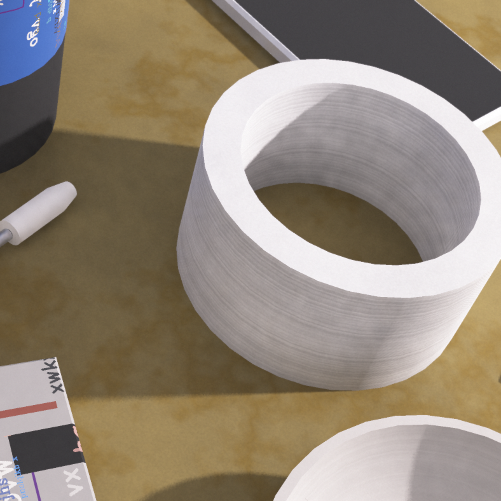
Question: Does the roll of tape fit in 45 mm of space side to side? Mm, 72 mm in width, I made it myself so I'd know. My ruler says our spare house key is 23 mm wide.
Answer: No.

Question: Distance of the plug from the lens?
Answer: 265 mm.

